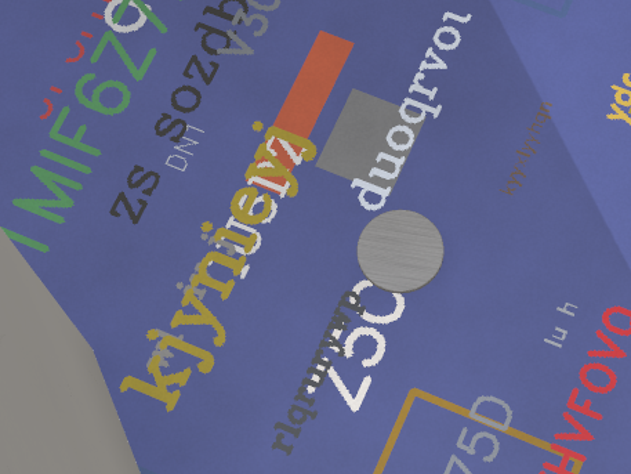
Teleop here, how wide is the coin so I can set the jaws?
2.4 centimeters
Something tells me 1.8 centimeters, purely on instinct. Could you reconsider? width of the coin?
2.4 centimeters
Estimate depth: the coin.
42.3 centimeters
